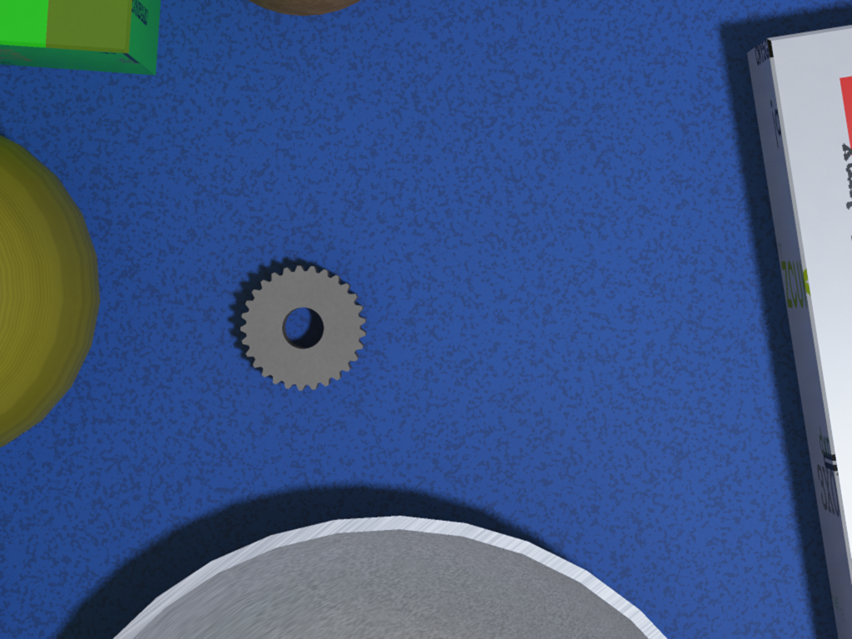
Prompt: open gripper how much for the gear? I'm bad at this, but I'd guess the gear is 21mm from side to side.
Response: About 28mm.

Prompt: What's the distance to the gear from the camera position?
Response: About 601mm.

